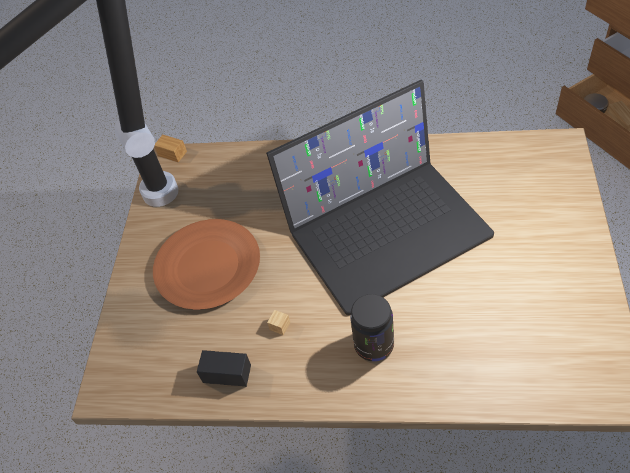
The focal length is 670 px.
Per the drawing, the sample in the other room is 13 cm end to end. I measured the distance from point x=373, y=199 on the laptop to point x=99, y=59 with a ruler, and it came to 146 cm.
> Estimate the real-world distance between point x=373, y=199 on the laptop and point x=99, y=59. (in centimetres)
146
